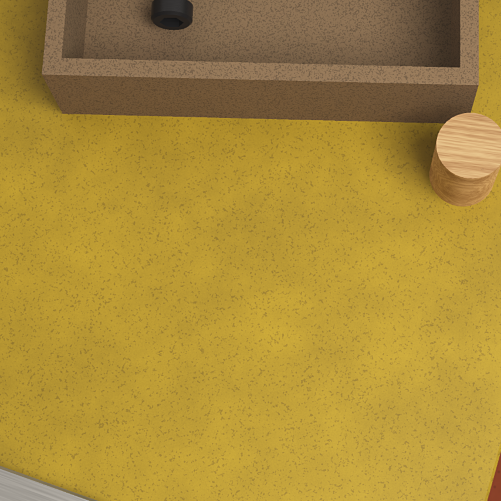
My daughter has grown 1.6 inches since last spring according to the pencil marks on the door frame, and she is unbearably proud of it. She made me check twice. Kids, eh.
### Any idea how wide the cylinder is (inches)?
Around 1.8 inches, I'd say.

